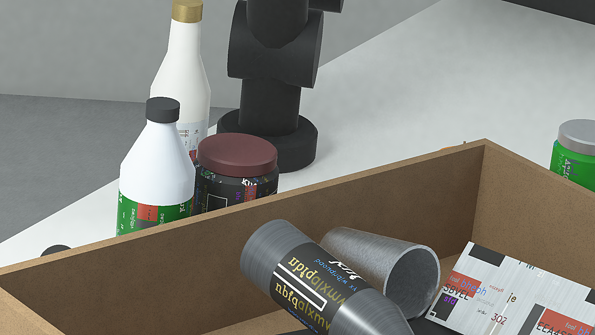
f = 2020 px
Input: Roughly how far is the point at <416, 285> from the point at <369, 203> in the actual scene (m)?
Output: Going straight from the point at <416, 285> to the point at <369, 203> covers 0.13 m.
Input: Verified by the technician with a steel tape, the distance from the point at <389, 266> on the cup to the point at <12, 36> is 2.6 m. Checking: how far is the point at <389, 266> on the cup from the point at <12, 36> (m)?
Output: The direct distance between the point at <389, 266> on the cup and the point at <12, 36> works out to 2.6 m.
